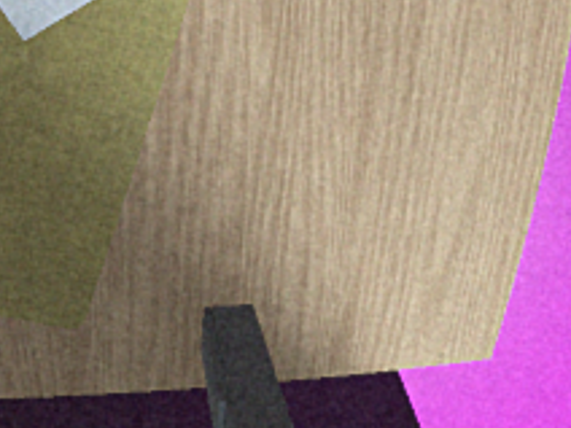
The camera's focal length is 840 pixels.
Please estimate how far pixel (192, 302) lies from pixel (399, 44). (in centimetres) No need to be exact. Approx. 20 centimeters.
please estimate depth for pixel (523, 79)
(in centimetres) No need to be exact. Approx. 48 centimeters.
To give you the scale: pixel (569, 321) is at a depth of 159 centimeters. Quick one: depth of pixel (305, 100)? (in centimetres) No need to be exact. Approx. 46 centimeters.
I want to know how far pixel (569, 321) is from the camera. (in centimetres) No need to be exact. 159 centimeters.
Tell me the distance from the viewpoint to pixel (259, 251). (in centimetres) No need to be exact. Approx. 51 centimeters.
